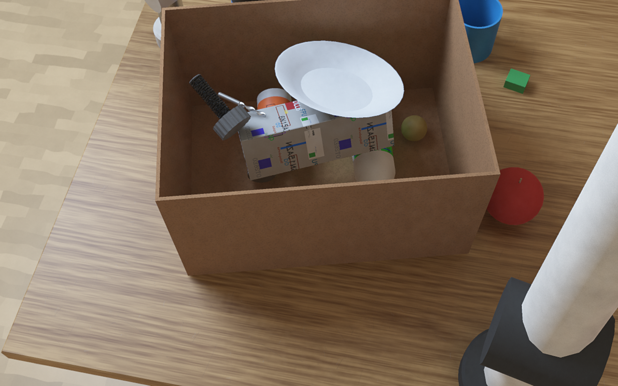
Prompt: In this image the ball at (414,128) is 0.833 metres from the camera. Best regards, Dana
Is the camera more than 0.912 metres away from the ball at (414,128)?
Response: No.

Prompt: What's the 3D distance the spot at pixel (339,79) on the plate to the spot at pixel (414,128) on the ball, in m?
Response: It comes to 0.128 metres.

